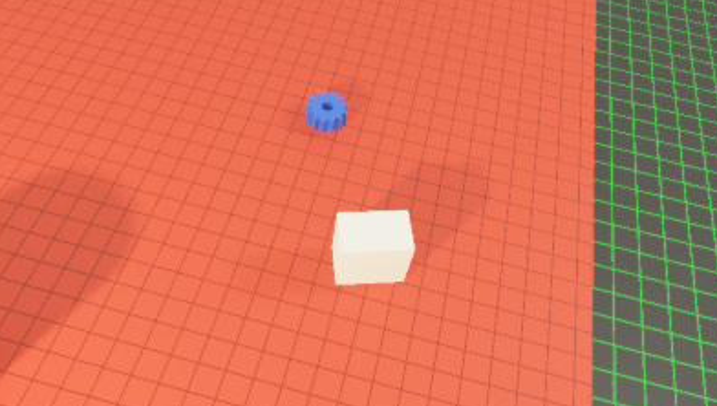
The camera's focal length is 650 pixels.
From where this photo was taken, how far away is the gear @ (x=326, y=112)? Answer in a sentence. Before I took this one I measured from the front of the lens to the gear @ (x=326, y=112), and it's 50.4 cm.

The camera sees the gear @ (x=326, y=112) at a depth of 50.4 cm.

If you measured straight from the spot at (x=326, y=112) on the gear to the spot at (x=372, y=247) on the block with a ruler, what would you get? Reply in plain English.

Straight-line distance, the spot at (x=326, y=112) on the gear to the spot at (x=372, y=247) on the block: 14.2 cm.

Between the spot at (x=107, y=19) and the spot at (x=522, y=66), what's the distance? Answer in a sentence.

Between the spot at (x=107, y=19) and the spot at (x=522, y=66), the distance is 37.1 cm.

